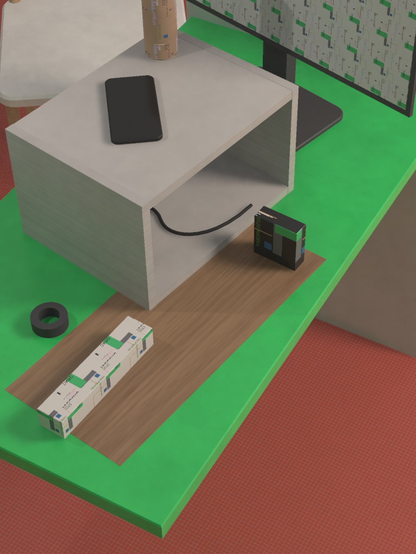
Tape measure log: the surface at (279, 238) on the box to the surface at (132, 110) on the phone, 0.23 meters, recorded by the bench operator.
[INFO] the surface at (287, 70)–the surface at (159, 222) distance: 0.29 meters
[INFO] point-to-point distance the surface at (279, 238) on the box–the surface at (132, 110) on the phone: 0.23 meters
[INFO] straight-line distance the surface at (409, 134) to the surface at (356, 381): 0.56 meters
